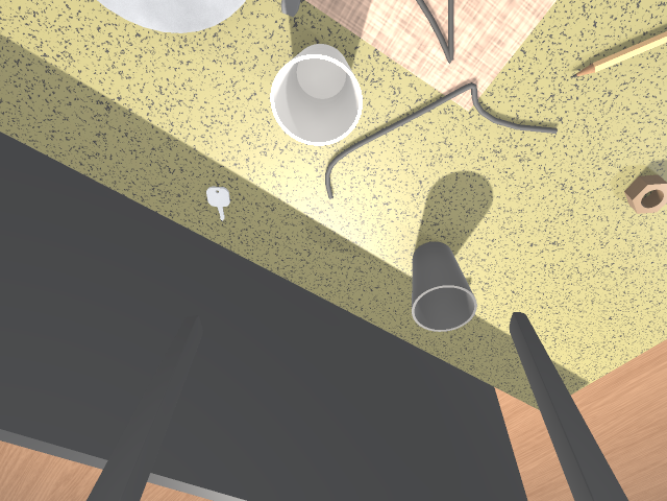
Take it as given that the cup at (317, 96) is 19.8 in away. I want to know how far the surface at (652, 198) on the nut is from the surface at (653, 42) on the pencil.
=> 8 in.
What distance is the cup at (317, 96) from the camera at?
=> 19.8 in.
